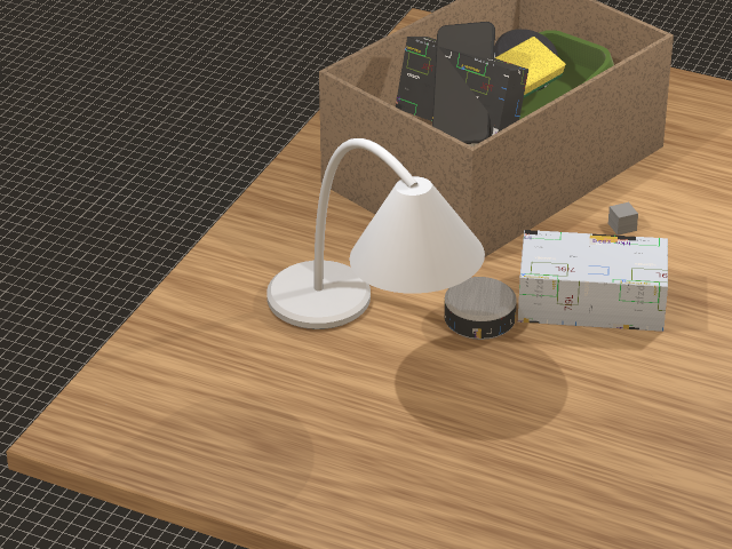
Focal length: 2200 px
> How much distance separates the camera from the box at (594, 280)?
About 2.56 m from the camera.
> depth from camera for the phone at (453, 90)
I'd estimate 2.72 m.
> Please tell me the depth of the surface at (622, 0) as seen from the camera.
About 4.72 m from the camera.
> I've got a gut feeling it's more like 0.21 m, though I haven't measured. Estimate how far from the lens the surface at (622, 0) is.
4.72 m.
